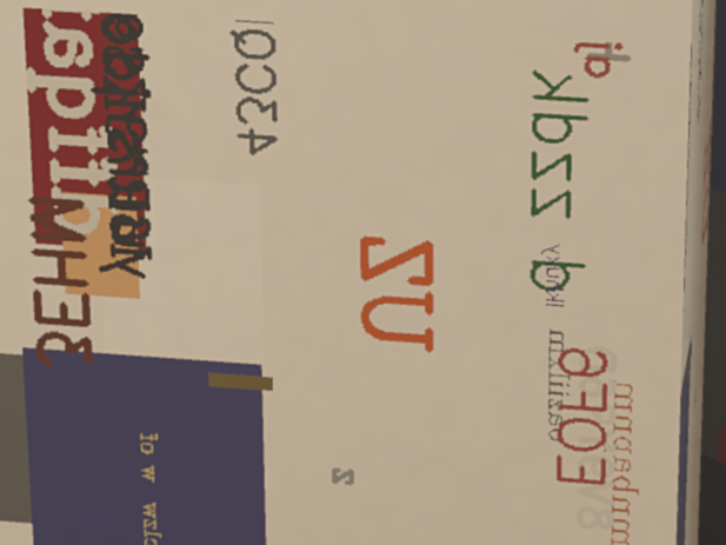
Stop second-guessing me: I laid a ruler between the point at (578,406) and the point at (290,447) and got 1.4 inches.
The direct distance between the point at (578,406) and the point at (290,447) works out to 1.4 inches.
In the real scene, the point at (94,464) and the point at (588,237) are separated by 2.7 inches, point to point.
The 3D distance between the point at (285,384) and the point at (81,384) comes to 1 inch.
